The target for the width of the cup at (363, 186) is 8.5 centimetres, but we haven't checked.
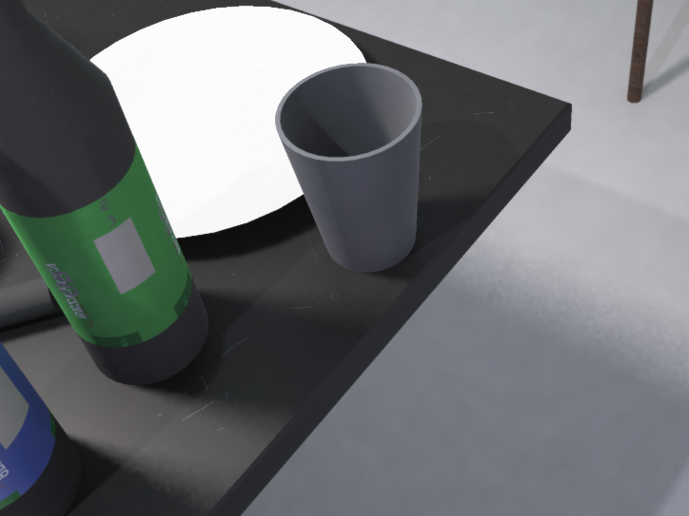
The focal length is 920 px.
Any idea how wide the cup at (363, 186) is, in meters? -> Measured across, the cup at (363, 186) comes to 0.072 metres.
